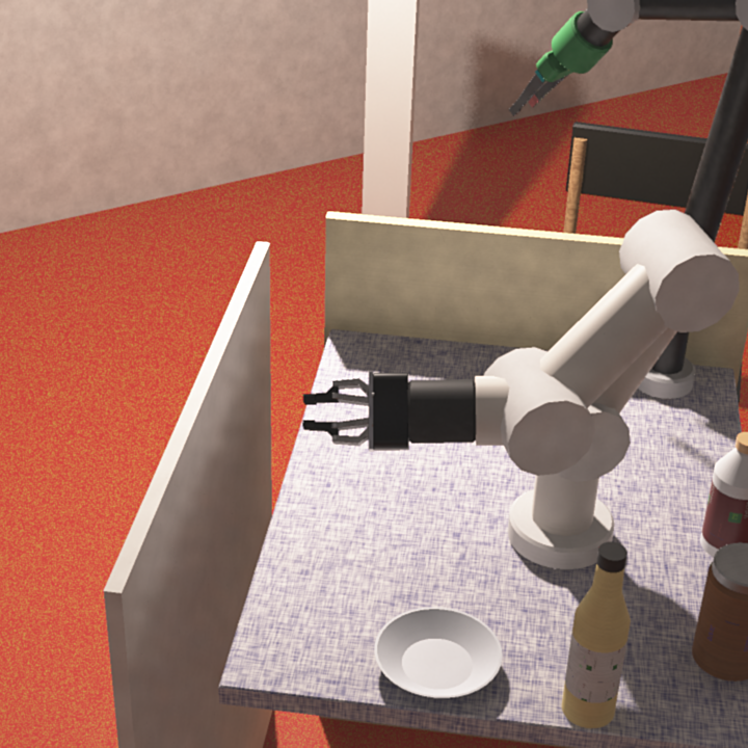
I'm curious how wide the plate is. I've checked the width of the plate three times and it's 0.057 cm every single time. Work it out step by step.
0.057 cm can't be right, so I'll go by the picture.
Distance ≈ 166.4 cm
Endpoints: (375, 652), (501, 652)
Apparent size = 501 - 375 = 126 px
Focal length ≈ 1440 px
Real size = distance * apparent size / focal length = 166.4 * 126 / 1440 = 14.6 cm
